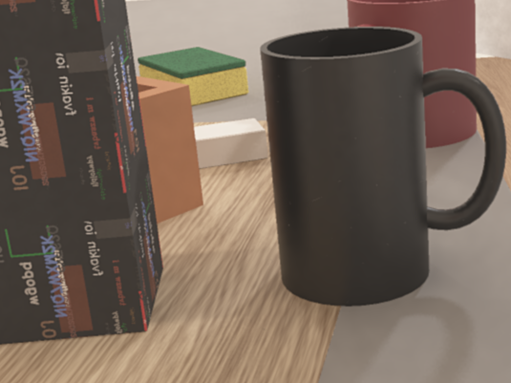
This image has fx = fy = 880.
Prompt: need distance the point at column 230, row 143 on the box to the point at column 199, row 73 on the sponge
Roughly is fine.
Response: Roughly 18 cm in a straight line.

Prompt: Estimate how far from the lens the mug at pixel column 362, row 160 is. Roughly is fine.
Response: Estimated at 38 cm.

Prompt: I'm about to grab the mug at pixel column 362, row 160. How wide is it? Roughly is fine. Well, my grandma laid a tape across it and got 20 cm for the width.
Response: Based on your figure, 20 cm.

